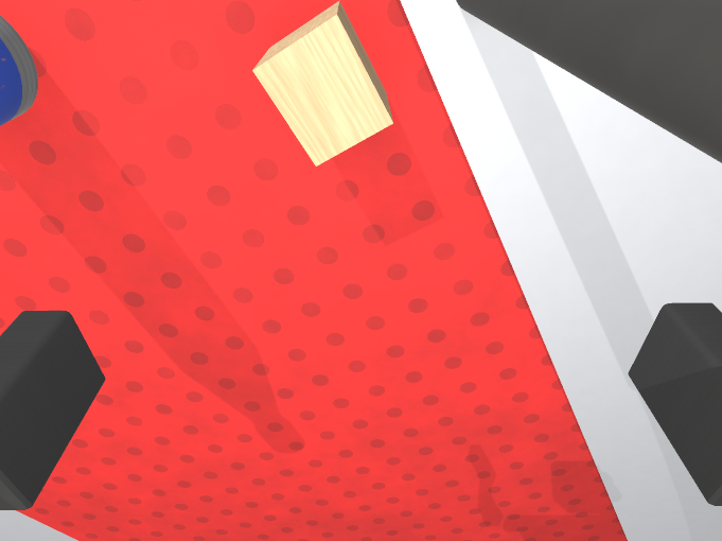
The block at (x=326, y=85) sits 20.1 centimeters from the camera.
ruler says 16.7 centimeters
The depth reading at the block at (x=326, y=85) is 16.7 centimeters.
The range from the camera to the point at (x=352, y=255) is 26.7 centimeters.
